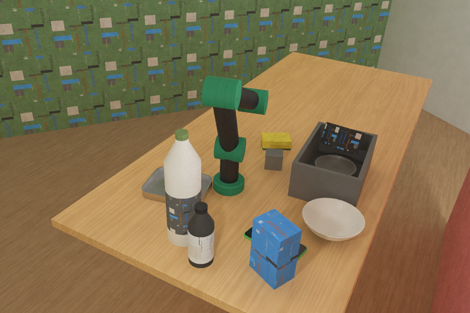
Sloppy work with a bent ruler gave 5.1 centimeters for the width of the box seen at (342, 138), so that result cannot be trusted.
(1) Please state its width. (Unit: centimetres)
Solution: Probably around 7 centimeters.
